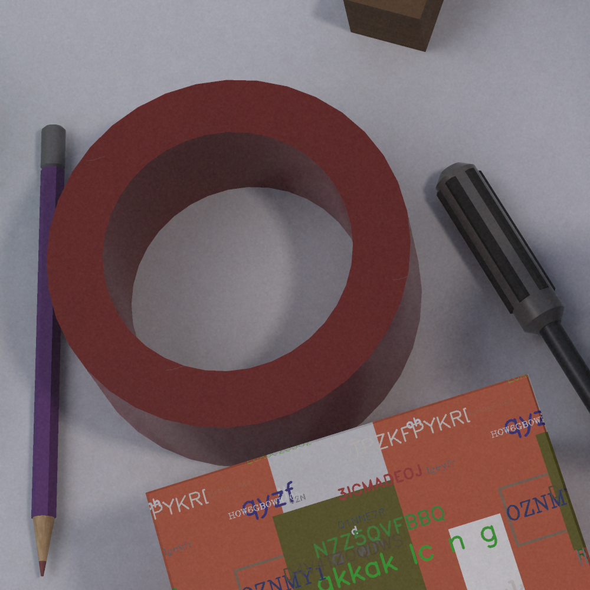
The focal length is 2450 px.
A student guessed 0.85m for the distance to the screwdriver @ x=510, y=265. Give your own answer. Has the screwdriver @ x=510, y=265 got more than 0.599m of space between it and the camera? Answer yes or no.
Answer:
Yes
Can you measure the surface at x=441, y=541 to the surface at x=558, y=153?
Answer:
0.164m
